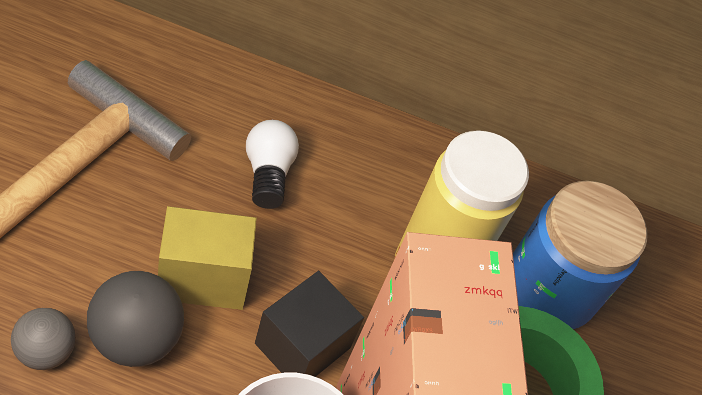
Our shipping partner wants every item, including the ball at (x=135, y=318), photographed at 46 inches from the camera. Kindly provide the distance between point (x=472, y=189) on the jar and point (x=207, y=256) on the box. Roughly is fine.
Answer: approx. 7 inches
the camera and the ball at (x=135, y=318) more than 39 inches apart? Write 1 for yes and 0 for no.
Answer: 0
